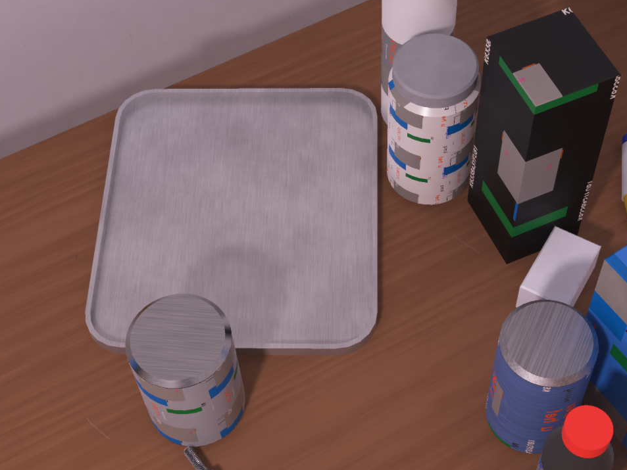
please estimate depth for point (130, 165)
101.7 cm
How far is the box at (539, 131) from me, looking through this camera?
80.4 cm
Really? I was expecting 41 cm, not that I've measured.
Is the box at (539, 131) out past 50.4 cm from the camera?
Yes
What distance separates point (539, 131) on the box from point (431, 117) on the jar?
10.2 cm
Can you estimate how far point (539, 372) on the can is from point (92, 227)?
41.6 cm
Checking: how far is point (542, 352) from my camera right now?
76.8 cm
